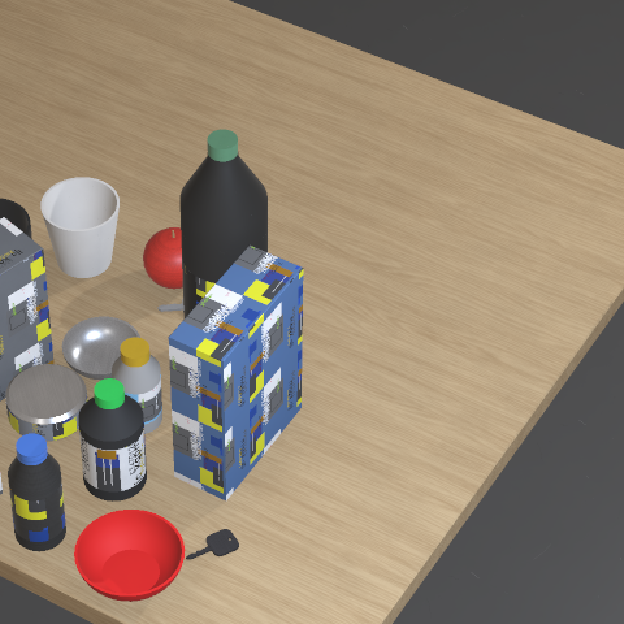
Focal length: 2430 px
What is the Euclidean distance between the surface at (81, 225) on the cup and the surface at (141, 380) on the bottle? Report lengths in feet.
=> roughly 1 ft
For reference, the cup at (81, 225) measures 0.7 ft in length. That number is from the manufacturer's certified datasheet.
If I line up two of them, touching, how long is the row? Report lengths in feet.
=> 1.4 ft
